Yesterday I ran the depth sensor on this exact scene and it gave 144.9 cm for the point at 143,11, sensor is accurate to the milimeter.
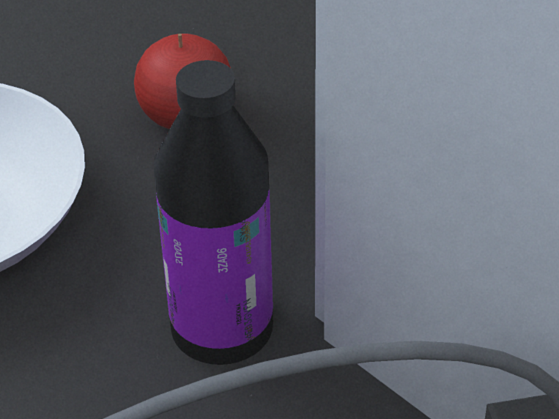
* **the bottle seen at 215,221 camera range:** 100.4 cm
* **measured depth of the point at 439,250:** 95.3 cm
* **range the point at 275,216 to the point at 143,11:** 33.1 cm
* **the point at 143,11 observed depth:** 144.9 cm
